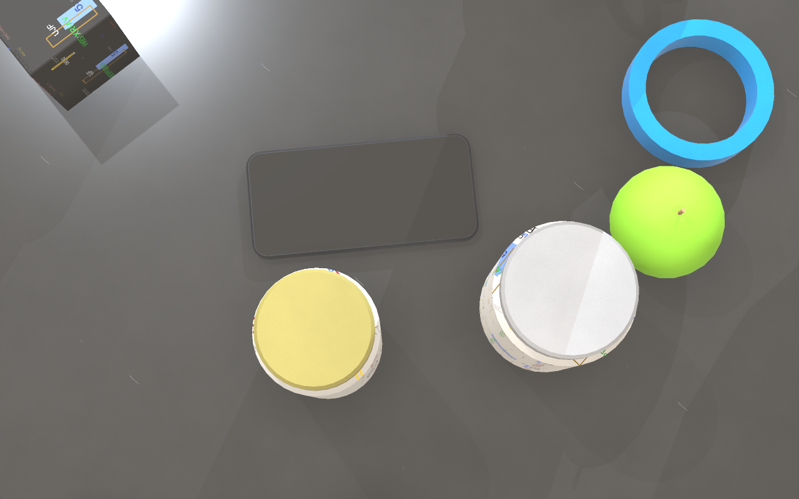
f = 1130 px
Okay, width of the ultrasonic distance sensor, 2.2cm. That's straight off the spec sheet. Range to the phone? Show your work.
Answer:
Physical size ≈ 7.5 cm
Edges: (357, 143), (367, 250)
Apparent size = √((367 − 357)² + (250 − 143)²) = 107 px
Distance from the camera = focal length × physical size ÷ apparent size = 1130 × 7.5 ÷ 107 = 79.2 cm
